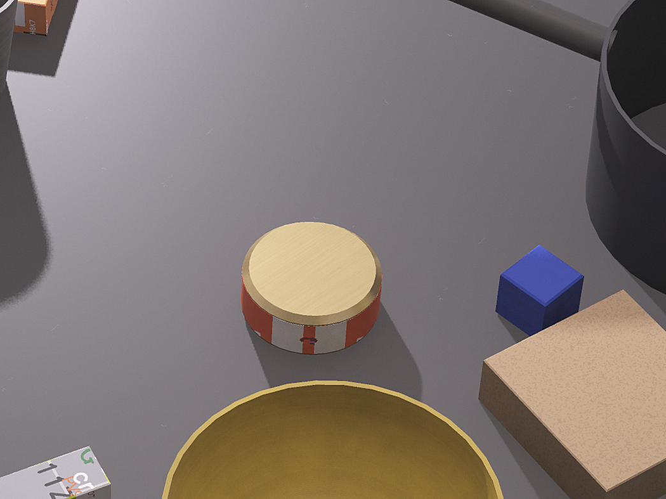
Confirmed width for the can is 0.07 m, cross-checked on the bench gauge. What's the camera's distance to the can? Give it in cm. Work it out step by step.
Physical size: about 7.0 cm (given)
Edges: (242, 285), (380, 291)
Size in pixels = sqrt((380 - 242)^2 + (291 - 285)^2) = 138 px
Focal length: about 2940 px
Depth = focal length * physical size / size in pixels = 2940 * 7.0 / 138 = 149.1 cm
